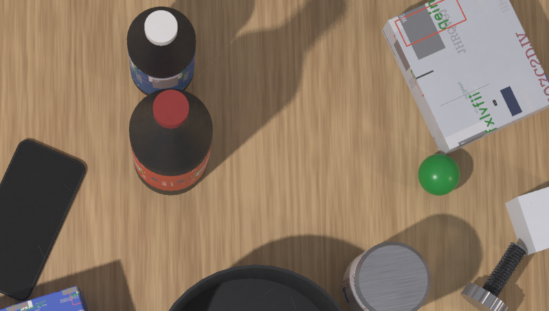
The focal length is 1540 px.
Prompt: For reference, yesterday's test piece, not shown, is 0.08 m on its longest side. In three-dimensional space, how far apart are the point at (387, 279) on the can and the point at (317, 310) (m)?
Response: about 0.12 m

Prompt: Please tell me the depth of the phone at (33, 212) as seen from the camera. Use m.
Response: about 1.55 m

